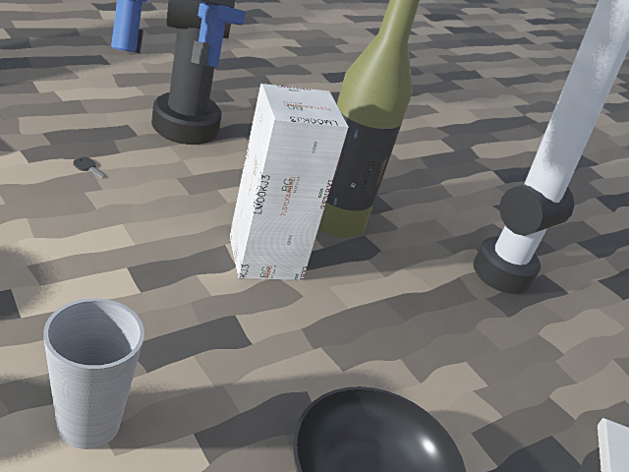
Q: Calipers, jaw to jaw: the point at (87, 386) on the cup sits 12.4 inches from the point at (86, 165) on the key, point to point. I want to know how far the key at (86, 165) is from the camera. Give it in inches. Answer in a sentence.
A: The distance from the camera to the key at (86, 165) is 24.8 inches.
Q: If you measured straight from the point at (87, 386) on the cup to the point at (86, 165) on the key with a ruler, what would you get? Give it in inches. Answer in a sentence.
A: The vector from the point at (87, 386) on the cup to the point at (86, 165) on the key has a length of 12.4 inches.
